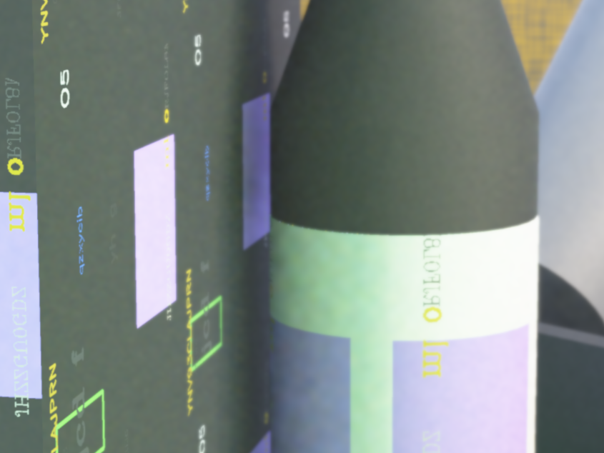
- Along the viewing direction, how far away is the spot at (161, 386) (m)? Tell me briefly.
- It's roughly 0.38 m from the lens.
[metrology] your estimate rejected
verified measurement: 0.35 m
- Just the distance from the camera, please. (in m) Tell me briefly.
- I'll go with the given 0.35 m.
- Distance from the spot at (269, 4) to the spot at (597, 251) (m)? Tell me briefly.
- I get 0.14 m.
